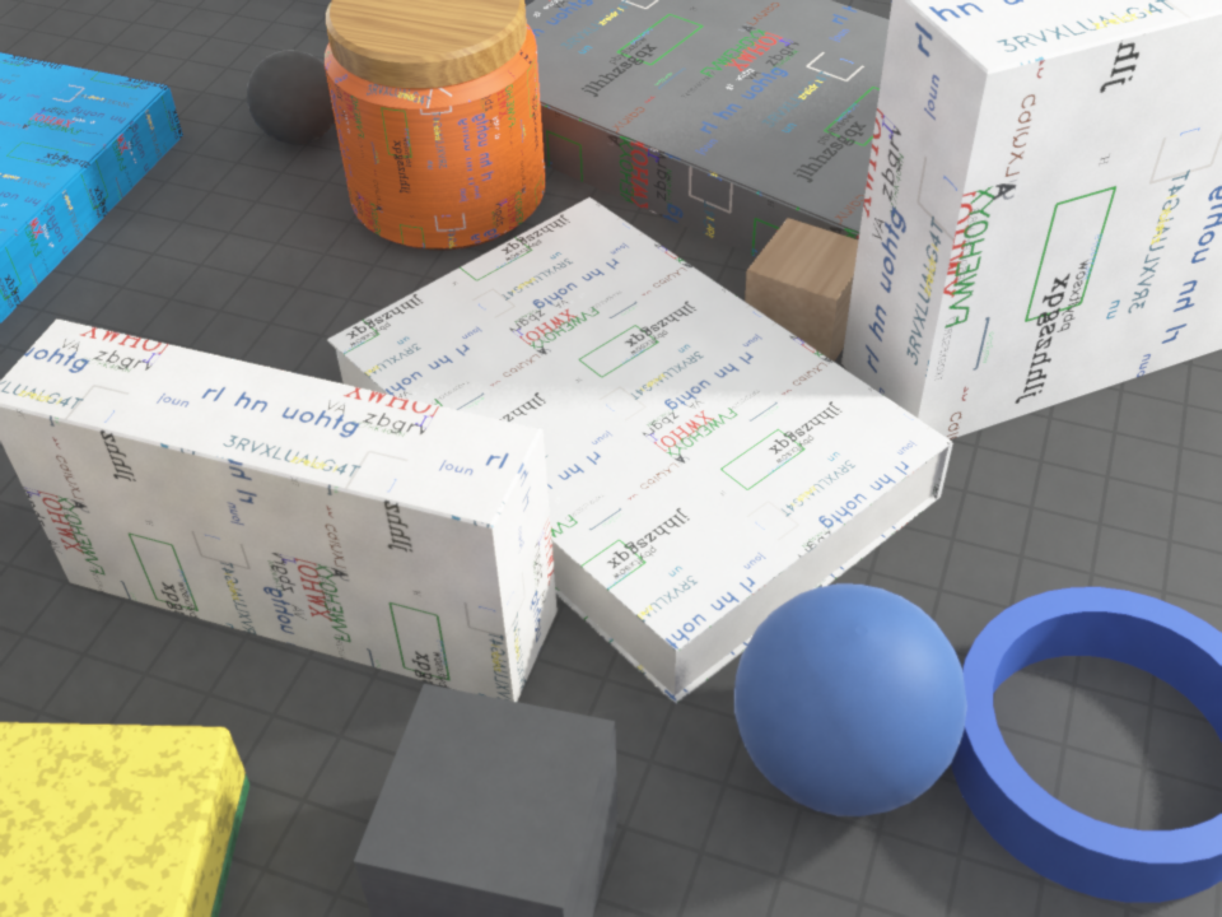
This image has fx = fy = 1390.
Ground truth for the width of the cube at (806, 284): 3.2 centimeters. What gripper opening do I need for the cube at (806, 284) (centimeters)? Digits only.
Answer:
3.2
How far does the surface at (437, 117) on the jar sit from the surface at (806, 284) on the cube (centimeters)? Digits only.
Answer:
12.6
